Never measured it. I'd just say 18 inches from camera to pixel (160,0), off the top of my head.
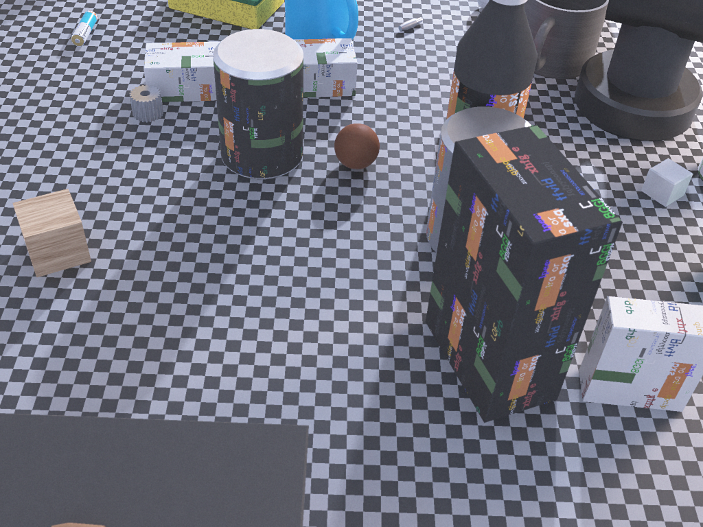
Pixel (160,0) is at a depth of 38 inches.
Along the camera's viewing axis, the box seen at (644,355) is 22 inches out.
